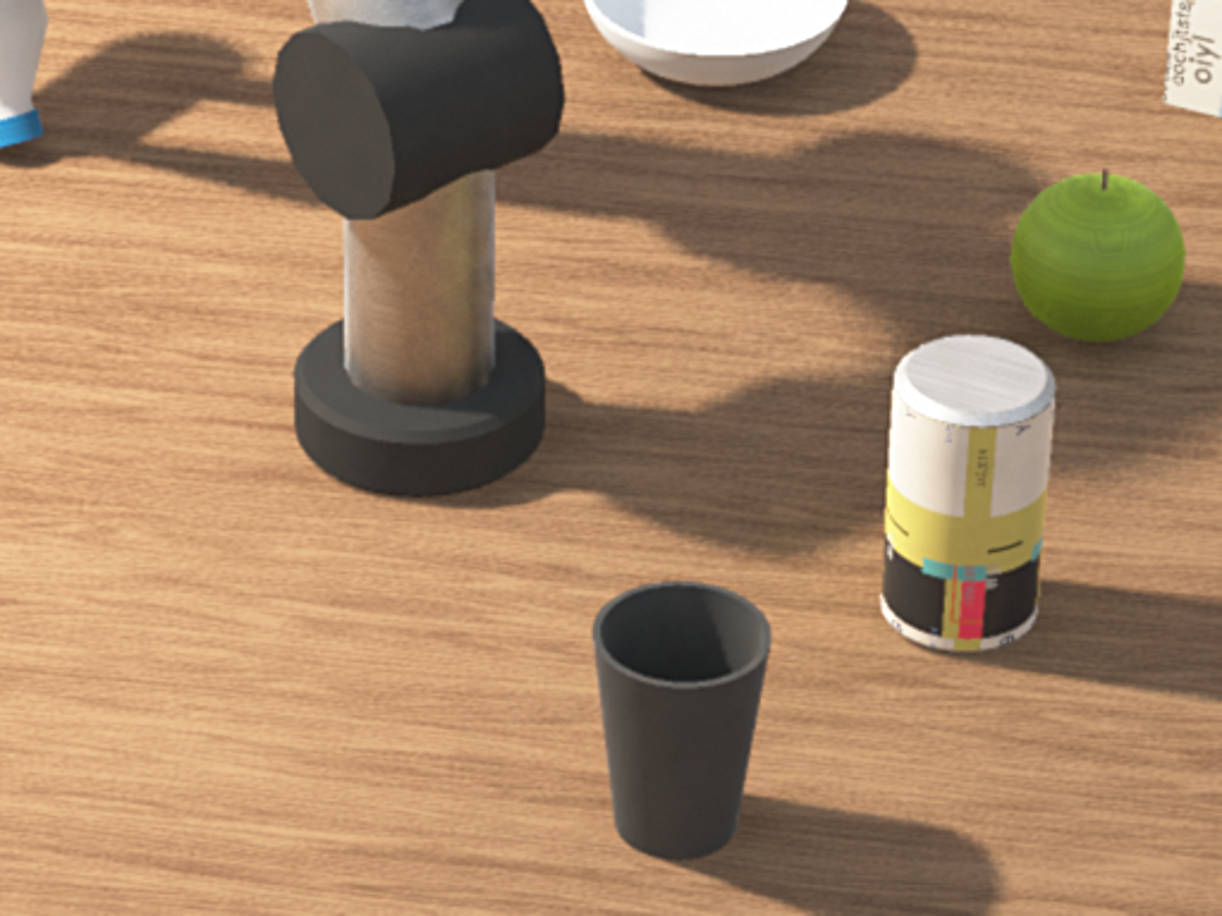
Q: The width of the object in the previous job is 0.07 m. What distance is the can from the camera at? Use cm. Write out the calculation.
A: Real size: about 6.5 cm
Edges: (887, 489), (1045, 499)
Size in the image = sqrt((1045 - 887)^2 + (499 - 489)^2) = 158 px
Focal length: about 4830 px
Distance = focal length * real size / size in the image = 4830 * 6.5 / 158 = 198.7 cm
